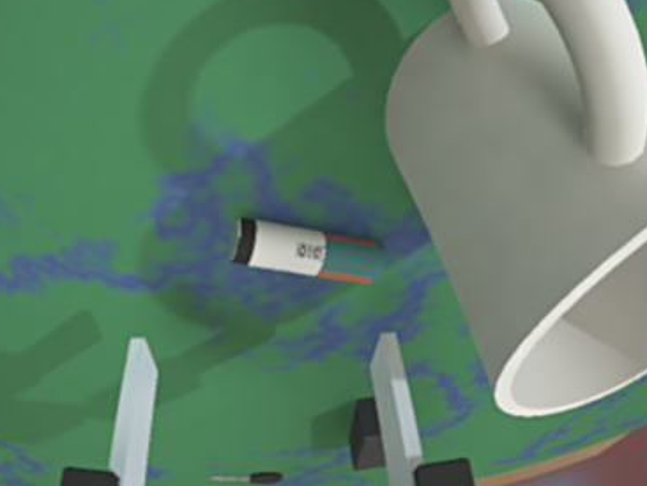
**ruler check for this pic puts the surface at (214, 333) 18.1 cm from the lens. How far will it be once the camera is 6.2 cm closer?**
11.9 cm

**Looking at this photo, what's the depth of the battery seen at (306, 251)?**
Approximately 13.6 cm

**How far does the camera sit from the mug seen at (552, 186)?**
Approximately 6.1 cm

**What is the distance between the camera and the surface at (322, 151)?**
Approximately 12.6 cm

